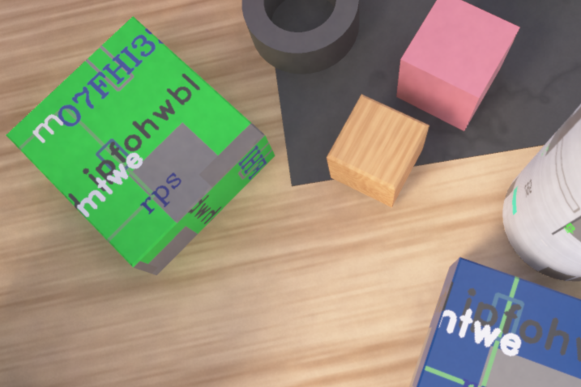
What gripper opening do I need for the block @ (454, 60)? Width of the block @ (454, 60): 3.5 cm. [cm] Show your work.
True span = 3.5 cm, as given
Answer: 3.5 cm
